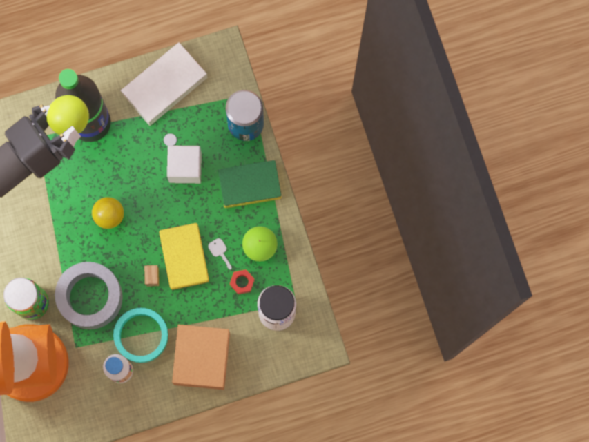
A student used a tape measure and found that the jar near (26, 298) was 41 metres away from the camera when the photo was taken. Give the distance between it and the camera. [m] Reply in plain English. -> 41 metres can't be right. It looks like about 2.6 metres.
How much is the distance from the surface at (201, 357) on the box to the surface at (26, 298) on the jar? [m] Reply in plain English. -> It's about 0.32 metres.
